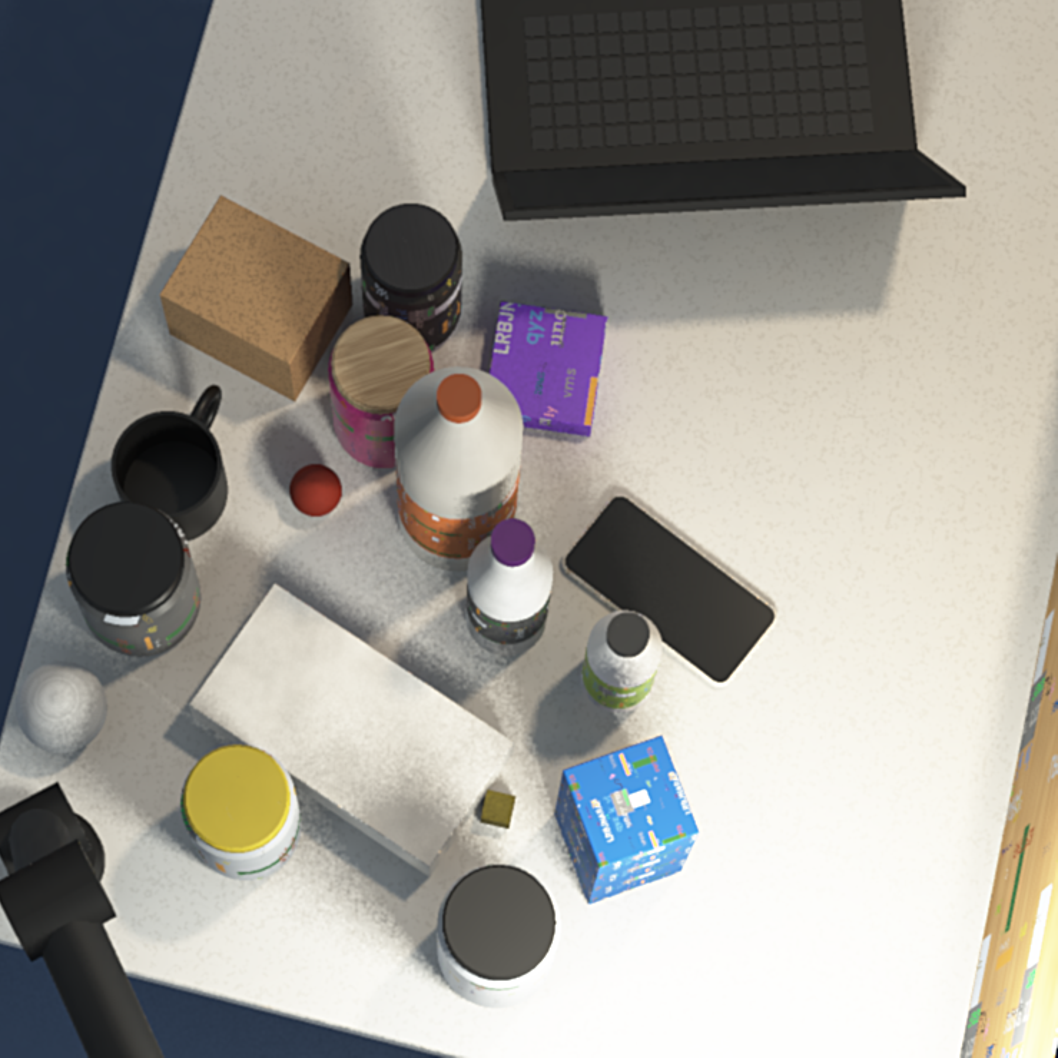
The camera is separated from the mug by 2.47 m.
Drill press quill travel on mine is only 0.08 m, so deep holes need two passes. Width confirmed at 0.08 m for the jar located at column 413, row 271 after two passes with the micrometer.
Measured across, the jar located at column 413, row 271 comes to 0.08 m.
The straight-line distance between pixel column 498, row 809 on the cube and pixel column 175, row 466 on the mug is 0.39 m.
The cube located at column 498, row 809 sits 2.6 m from the camera.
